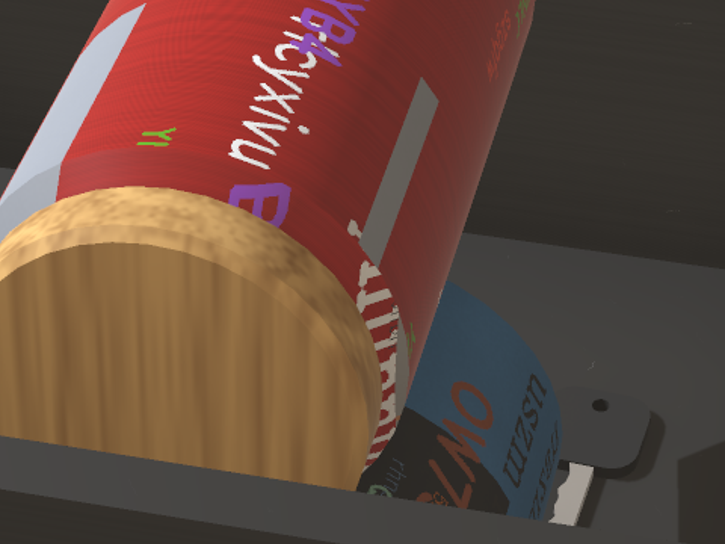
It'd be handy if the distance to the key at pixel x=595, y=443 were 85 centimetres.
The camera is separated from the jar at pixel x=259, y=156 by 49.8 centimetres.
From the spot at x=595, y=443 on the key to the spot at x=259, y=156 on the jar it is 20.4 centimetres.
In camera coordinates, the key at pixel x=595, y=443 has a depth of 68.2 centimetres.
